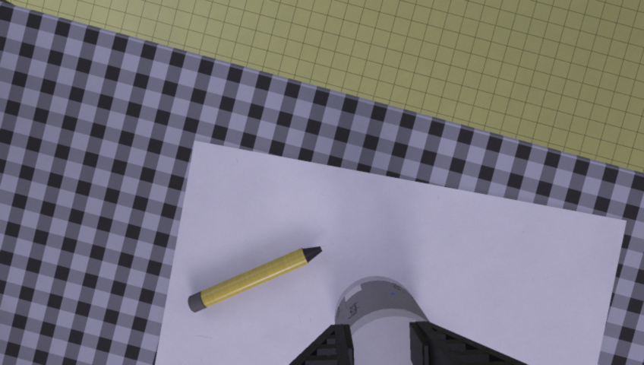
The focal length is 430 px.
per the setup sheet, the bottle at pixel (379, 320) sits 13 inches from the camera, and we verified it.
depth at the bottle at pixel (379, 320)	13 inches
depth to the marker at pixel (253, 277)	17.5 inches
